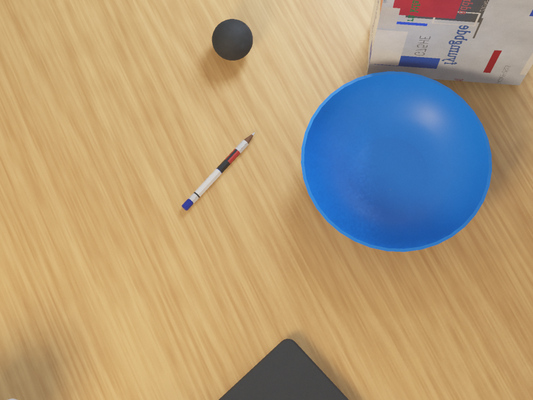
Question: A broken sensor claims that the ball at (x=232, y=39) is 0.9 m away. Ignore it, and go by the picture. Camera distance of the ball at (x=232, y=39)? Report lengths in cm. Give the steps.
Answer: Actual span ≈ 4.2 cm
Edge pixels: (212, 39), (252, 39)
Apparent span = 252 - 212 = 40 px
Focal length ≈ 910 px
Distance from the camera = focal length · actual span / apparent span = 910 · 4.2 / 40 = 95.5 cm
